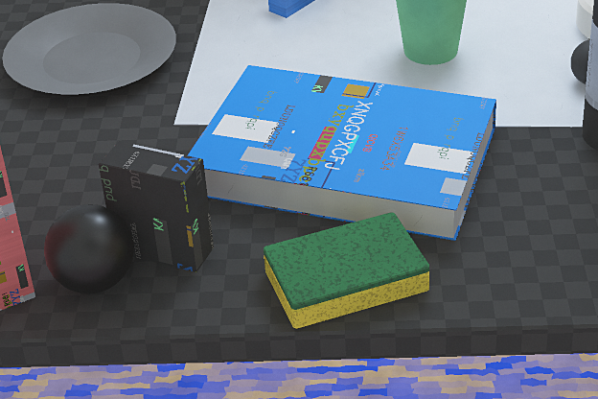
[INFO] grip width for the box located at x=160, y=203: 8.2cm
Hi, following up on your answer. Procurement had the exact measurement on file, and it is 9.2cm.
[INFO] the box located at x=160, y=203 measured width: 9.2cm
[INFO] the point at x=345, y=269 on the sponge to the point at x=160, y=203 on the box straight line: 16.5cm
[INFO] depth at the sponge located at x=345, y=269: 103.3cm
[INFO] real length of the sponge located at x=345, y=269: 12.5cm
